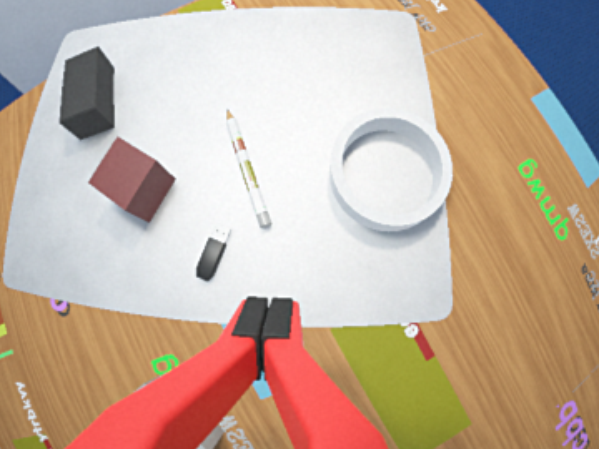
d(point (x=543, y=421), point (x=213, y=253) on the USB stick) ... 31.1 cm.
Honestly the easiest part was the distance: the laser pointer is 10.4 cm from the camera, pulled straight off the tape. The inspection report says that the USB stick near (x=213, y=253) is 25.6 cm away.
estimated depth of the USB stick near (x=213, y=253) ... 25.6 cm.
